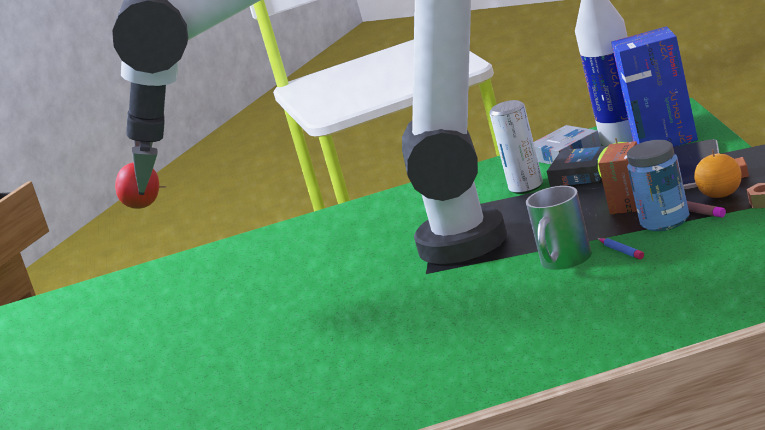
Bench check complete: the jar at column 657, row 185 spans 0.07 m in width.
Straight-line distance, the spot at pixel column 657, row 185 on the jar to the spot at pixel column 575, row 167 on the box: 0.29 m.
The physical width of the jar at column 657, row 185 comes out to 0.07 m.
